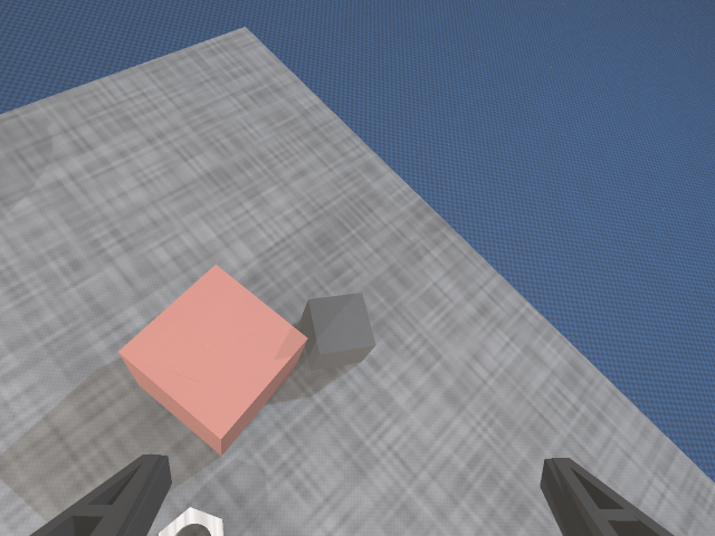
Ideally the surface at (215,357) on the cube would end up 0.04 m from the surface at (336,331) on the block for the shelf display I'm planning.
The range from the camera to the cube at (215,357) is 0.15 m.
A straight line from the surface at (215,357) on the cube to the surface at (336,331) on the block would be 0.05 m long.
